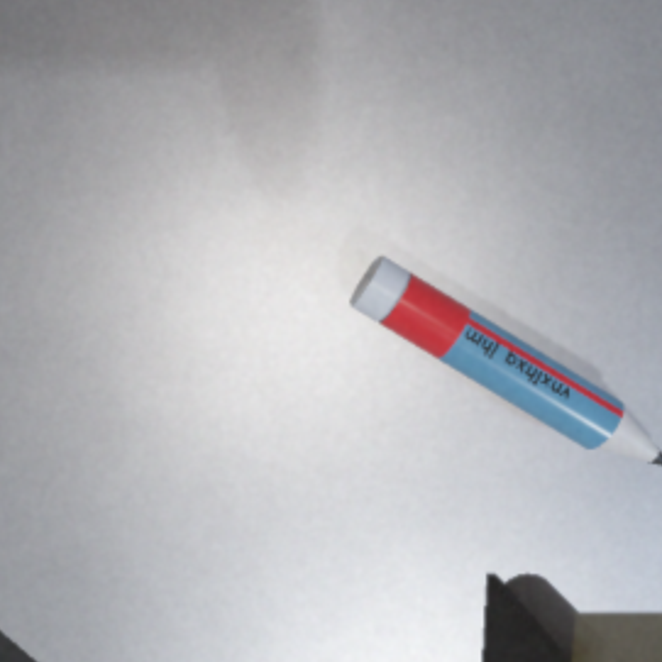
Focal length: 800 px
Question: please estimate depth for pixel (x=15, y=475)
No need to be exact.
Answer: ~0.24 m

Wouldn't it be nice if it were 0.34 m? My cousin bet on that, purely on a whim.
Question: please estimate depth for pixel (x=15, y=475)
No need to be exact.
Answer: ~0.24 m

